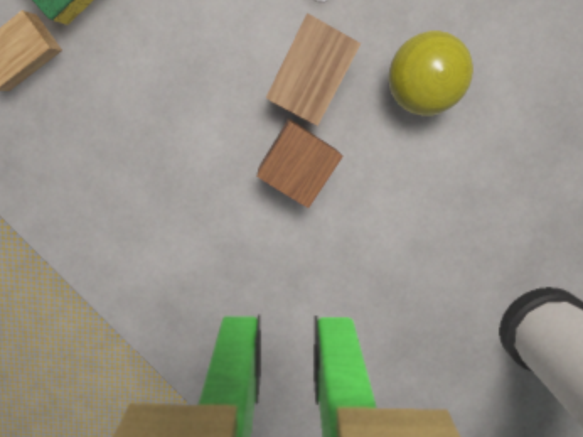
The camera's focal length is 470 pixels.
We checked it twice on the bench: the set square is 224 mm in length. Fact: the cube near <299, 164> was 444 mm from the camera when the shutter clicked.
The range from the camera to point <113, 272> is 530 mm.
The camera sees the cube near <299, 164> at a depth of 444 mm.
